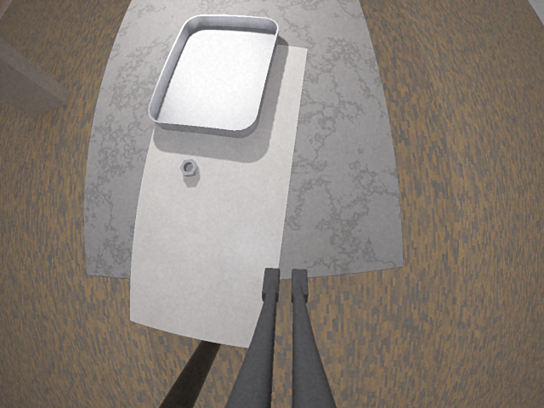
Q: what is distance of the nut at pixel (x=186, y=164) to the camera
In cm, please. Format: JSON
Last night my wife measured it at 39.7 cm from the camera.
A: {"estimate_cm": 39.7}
